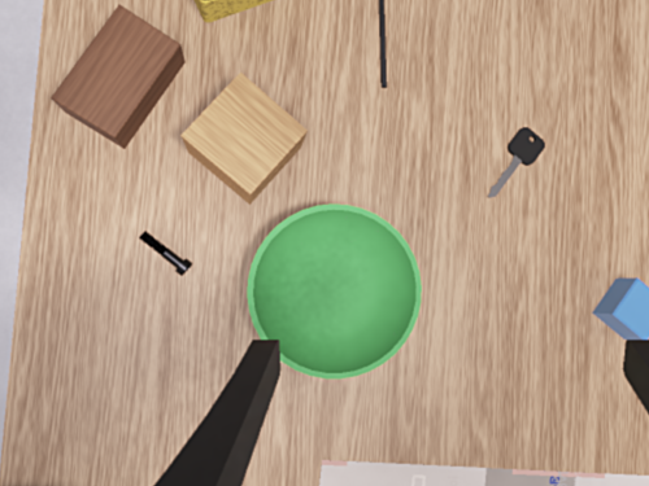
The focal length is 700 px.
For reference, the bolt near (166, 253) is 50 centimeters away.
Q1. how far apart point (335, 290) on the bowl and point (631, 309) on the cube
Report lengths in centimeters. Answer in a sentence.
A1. It comes to 22.3 centimeters.

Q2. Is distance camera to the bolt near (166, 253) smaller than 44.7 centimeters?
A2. no

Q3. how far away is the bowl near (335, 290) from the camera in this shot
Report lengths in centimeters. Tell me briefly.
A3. 51.5 centimeters from the camera.

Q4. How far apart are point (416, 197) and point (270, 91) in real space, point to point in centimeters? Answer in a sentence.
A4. It comes to 13.3 centimeters.

